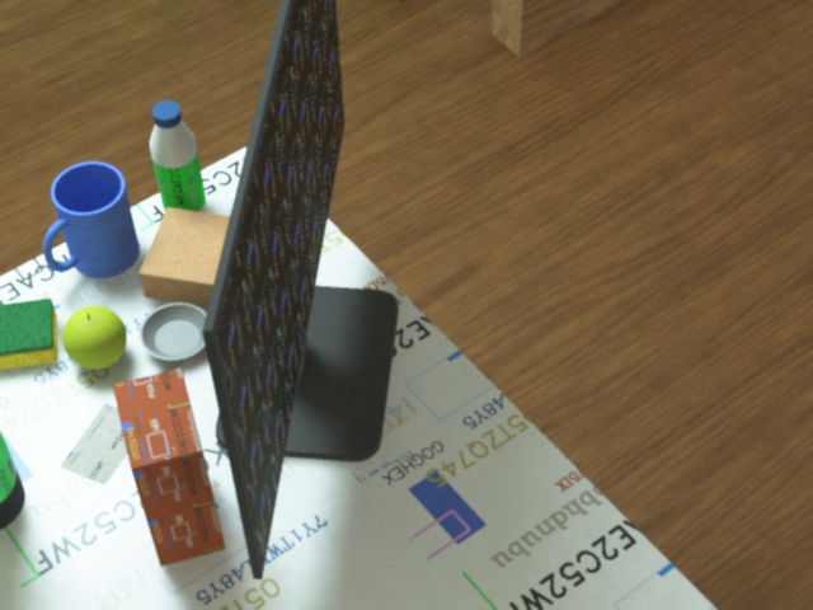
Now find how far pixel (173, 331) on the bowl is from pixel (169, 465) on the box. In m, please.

0.32 metres

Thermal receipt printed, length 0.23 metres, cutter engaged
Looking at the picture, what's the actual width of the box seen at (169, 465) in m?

0.06 metres

